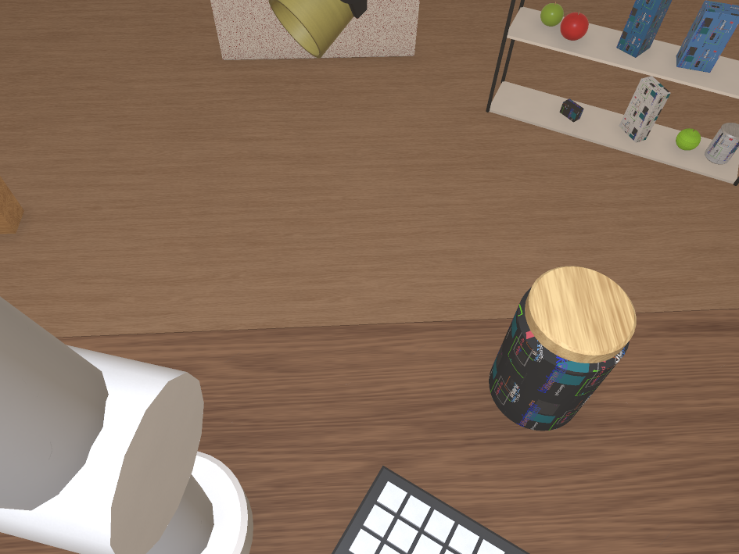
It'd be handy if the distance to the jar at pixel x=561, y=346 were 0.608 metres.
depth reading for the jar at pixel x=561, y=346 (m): 0.365
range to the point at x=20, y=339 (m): 0.17
